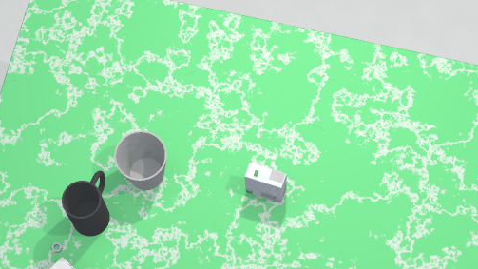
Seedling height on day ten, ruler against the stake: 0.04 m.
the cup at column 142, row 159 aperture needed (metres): 0.1
